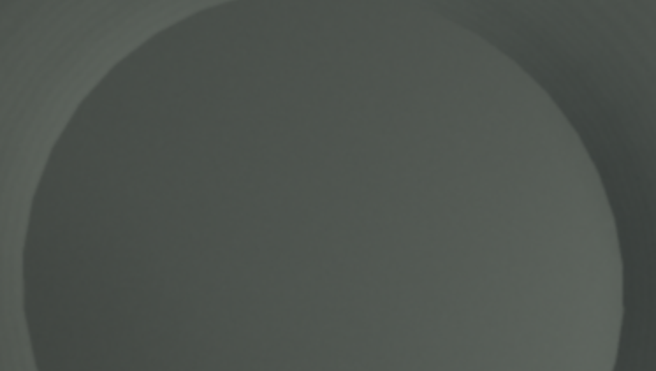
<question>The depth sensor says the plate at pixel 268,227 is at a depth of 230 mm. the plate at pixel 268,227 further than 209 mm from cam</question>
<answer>Yes</answer>
